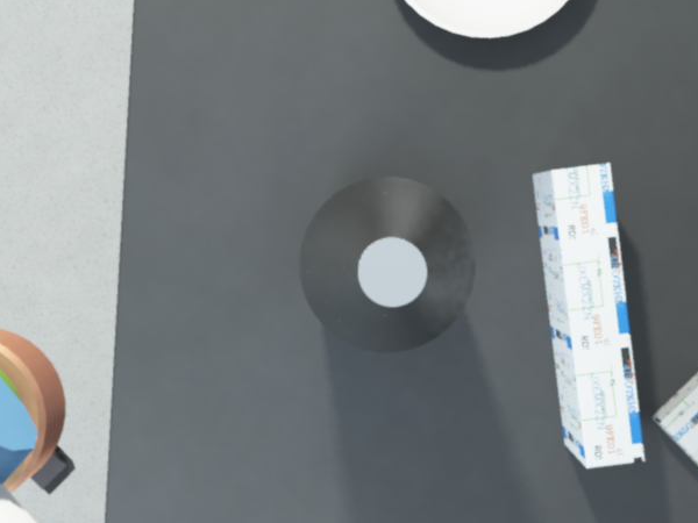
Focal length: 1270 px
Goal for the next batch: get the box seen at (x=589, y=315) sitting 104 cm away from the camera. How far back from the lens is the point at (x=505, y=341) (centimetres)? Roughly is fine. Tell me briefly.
87 cm from the camera.
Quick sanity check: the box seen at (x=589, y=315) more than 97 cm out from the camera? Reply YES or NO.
NO
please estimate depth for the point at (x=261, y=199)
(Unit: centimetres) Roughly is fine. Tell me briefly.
I'd say 86 cm.
